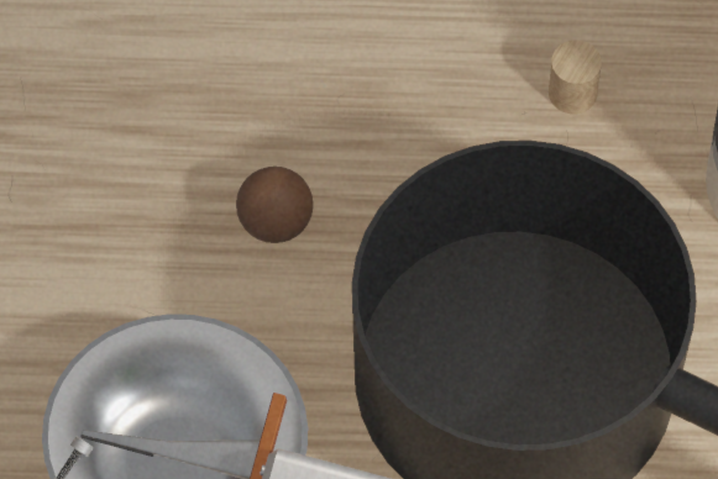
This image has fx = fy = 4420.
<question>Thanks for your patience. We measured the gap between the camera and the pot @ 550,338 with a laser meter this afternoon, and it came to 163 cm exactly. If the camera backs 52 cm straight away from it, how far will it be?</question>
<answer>Going by the figure you gave, it's 215 cm.</answer>
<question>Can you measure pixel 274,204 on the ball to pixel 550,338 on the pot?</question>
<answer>Straight line: 11 cm.</answer>
